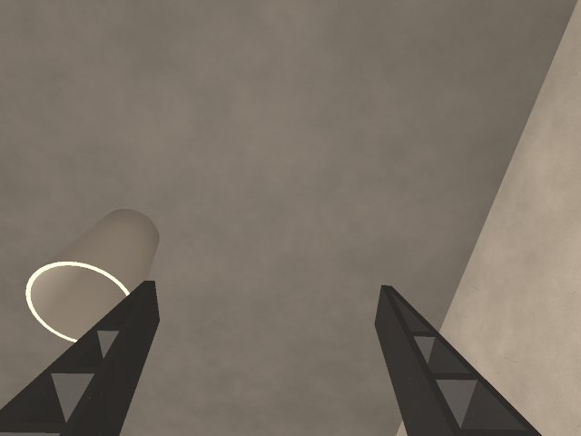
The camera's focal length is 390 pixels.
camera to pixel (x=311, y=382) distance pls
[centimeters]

about 45.3 cm

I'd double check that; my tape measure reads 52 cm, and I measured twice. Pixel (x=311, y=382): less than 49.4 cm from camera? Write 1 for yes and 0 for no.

0

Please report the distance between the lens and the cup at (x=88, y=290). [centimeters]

about 36.5 cm

